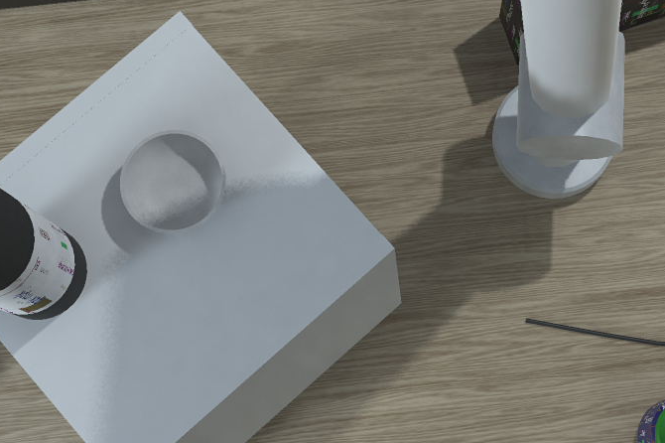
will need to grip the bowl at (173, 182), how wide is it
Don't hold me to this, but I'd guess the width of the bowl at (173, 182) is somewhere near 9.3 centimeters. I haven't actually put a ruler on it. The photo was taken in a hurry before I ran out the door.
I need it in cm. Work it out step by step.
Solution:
Depth: about 108.2 cm
Endpoints: (120, 181), (225, 181)
Apparent size = 225 - 120 = 105 px
Focal length: about 1360 px
Physical size = depth * apparent size / focal length = 108.2 * 105 / 1360 = 8.4 cm
